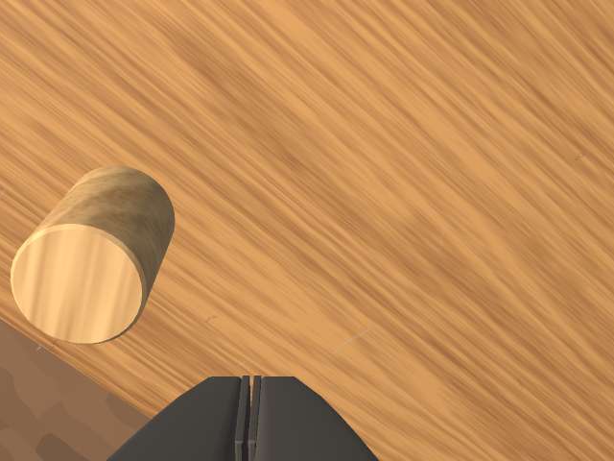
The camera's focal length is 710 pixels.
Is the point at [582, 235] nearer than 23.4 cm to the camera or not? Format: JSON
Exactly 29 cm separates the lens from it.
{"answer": false}
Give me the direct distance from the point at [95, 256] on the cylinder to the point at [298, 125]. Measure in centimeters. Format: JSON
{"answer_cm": 9.4}
